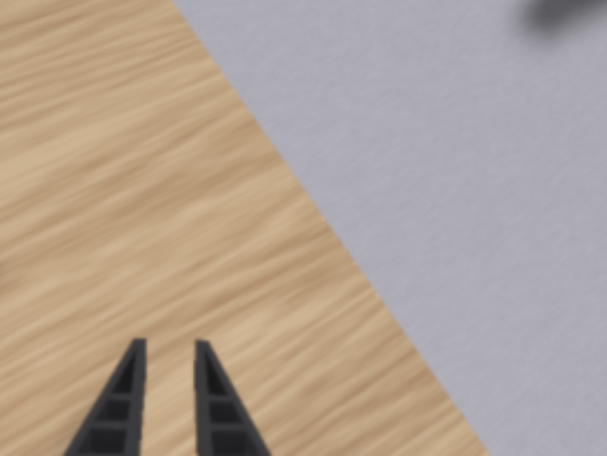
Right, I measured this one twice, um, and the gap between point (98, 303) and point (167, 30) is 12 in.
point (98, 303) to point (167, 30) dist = 12 in
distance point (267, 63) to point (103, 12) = 49.6 in
